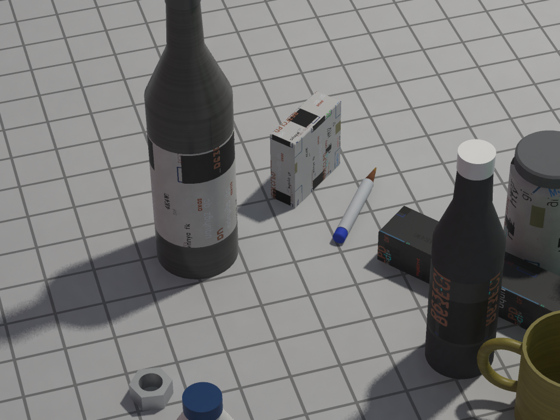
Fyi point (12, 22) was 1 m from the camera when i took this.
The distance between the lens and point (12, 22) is 1 m.
